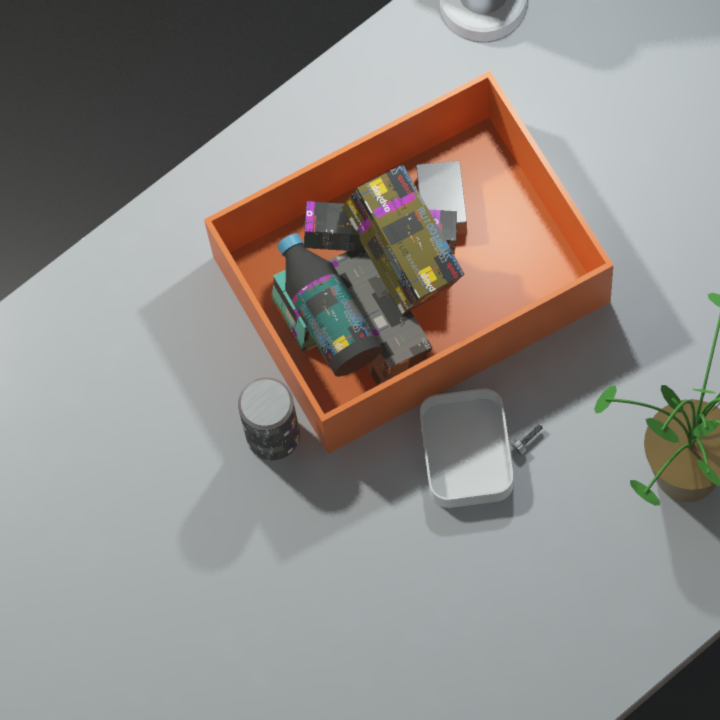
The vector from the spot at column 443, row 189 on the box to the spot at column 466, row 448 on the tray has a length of 0.33 m.
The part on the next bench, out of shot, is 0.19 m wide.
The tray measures 0.1 m across.
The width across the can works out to 0.06 m.
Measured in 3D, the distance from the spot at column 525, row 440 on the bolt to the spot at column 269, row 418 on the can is 0.32 m.
